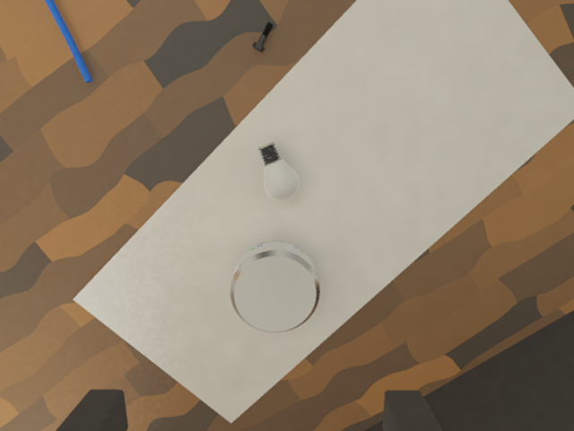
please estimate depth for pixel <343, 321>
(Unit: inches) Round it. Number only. 16
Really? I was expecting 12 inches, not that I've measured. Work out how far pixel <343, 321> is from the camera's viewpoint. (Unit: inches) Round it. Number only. 16
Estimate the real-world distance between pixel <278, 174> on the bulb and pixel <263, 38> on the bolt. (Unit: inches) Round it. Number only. 5
